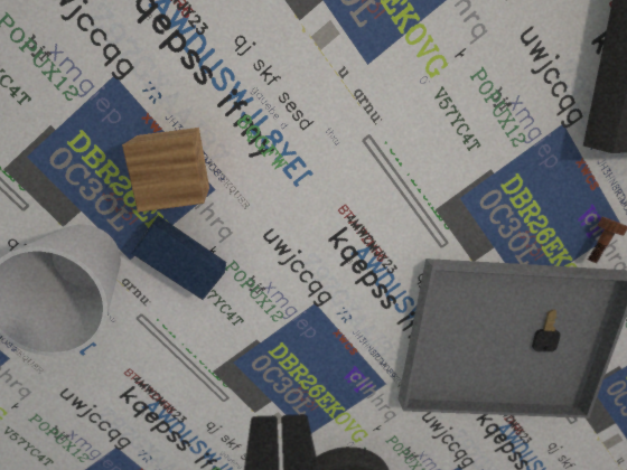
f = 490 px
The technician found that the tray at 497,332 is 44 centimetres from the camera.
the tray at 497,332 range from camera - 44 centimetres.
